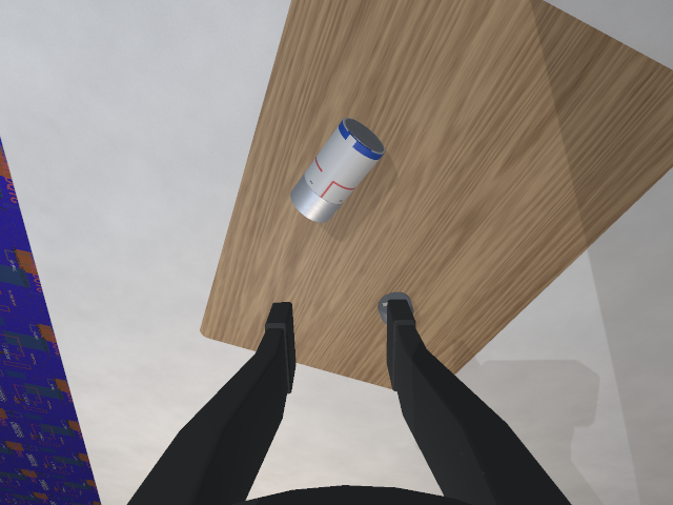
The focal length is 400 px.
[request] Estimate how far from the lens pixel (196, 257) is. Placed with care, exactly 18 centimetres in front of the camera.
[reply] From what you told me, 18 centimetres.
